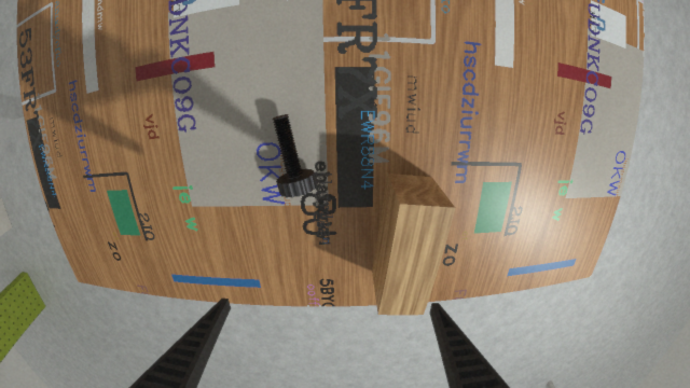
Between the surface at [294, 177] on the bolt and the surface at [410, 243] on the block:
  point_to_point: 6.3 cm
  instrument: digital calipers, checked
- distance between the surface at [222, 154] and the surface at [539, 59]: 18.4 cm.
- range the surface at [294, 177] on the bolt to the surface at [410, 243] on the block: 6.3 cm.
